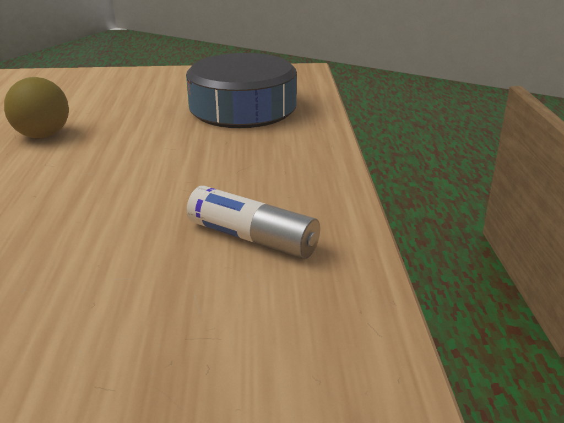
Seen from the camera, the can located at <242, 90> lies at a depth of 44 centimetres.
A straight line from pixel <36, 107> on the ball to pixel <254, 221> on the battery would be 20.2 centimetres long.
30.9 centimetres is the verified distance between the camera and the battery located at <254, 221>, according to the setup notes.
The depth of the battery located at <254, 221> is 30.9 centimetres.
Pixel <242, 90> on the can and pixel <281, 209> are 15.7 centimetres apart.
